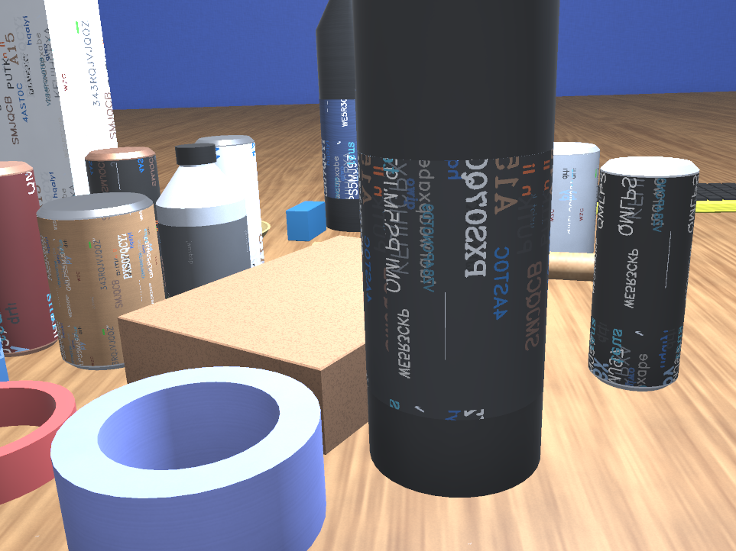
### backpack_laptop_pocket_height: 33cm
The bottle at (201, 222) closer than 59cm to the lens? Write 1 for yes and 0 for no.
1

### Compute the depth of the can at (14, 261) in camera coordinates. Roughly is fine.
48cm

